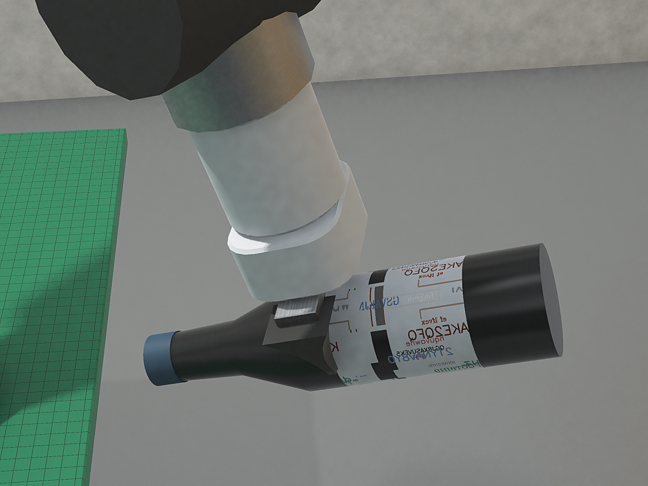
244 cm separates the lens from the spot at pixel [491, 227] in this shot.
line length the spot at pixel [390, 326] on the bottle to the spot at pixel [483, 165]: 215 cm
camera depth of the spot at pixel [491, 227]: 244 cm
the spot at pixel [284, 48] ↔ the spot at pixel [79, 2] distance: 8 cm
